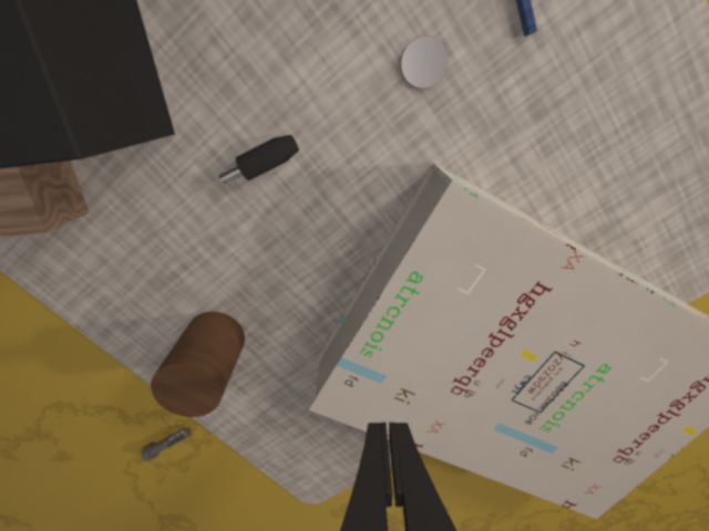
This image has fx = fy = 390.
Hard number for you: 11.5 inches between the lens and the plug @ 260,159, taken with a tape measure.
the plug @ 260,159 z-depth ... 11.5 inches.
